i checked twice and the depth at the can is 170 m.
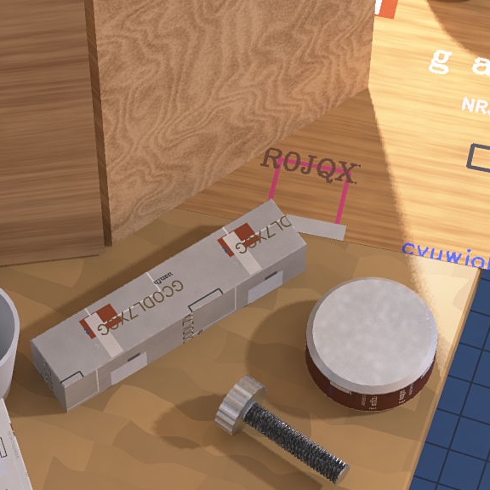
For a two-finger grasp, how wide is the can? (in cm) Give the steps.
170 m can't be right, so I'll go by the picture.
Distance from the camera ≈ 174.3 cm
Opposite edges: (305, 338), (436, 350)
Apparent span = √((436 − 305)² + (350 − 338)²) = 132 px
Focal length ≈ 2700 px
Physical span = distance from the camera × apparent span / focal length = 174.3 × 132 / 2700 = 8.5 cm
